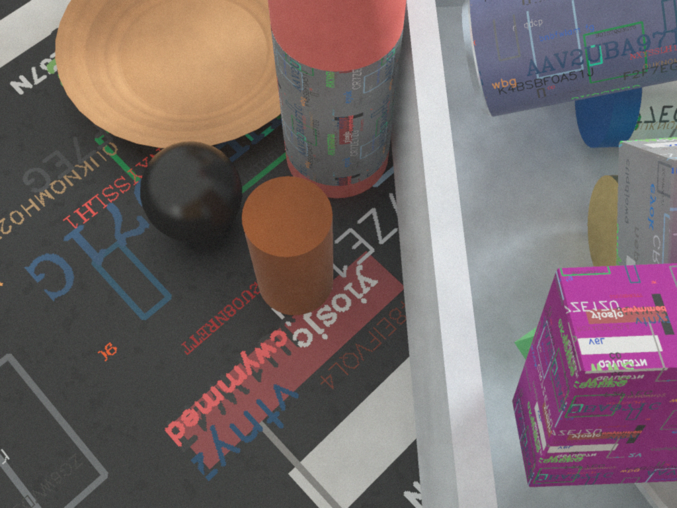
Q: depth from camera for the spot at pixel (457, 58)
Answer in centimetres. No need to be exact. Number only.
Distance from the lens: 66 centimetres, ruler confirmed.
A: 66
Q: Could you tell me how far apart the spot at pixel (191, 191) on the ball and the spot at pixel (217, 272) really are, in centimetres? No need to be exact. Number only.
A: 8
